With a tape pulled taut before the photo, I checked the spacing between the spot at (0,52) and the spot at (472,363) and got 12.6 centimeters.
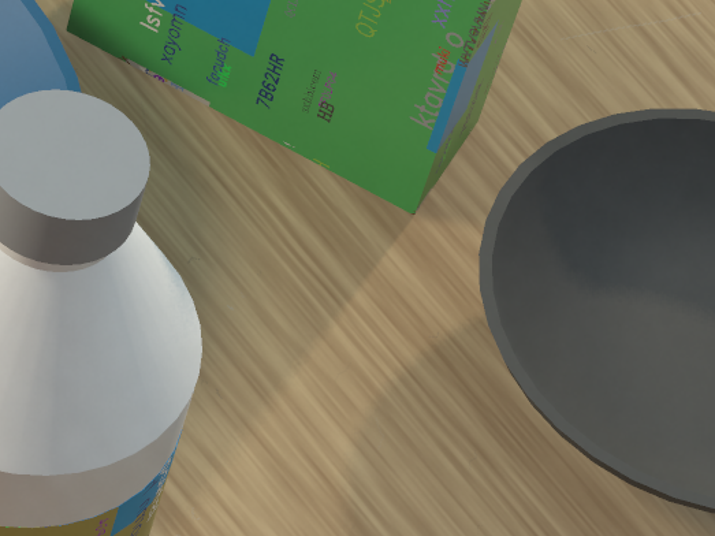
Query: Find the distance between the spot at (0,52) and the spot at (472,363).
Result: Straight-line distance, the spot at (0,52) to the spot at (472,363): 12.6 centimeters.
